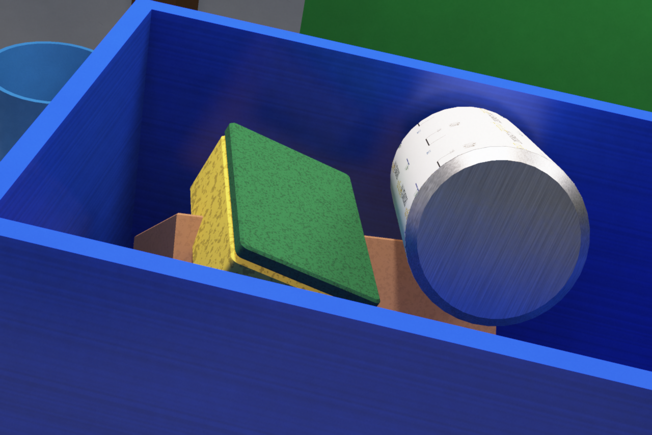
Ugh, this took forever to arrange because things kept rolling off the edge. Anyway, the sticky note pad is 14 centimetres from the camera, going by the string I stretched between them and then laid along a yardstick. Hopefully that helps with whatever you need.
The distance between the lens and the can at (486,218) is 42 centimetres.
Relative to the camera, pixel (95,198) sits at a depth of 52 centimetres.
